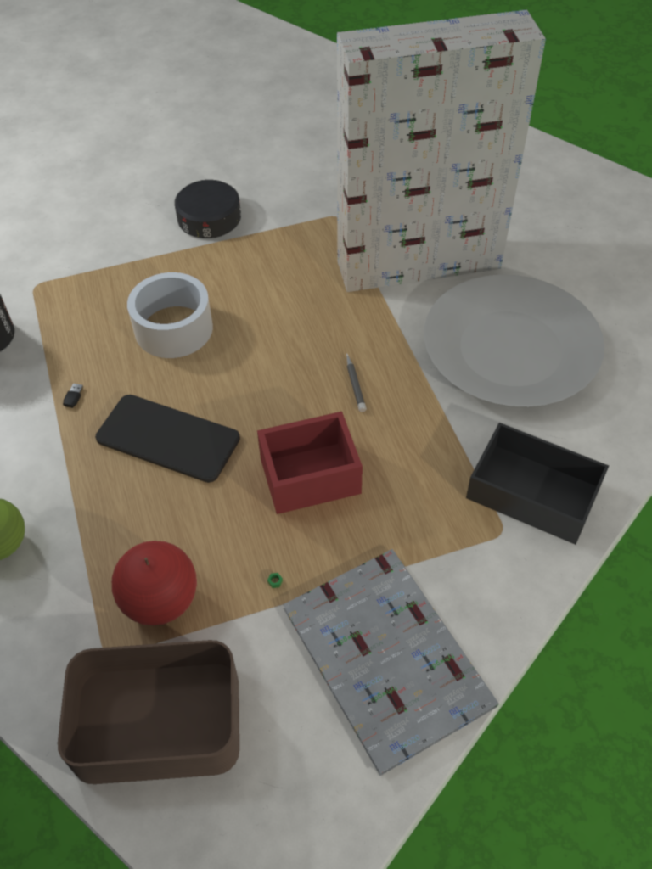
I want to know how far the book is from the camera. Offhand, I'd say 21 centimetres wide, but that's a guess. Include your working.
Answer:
Real size ≈ 12.2 cm
Endpoints: (331, 690), (444, 624)
Size in pixels = √((444 − 331)² + (690 − 624)²) = 131 px
Focal length ≈ 890 px
Distance from the camera = focal length × real size ÷ size in pixels = 890 × 12.2 ÷ 131 = 82.9 cm
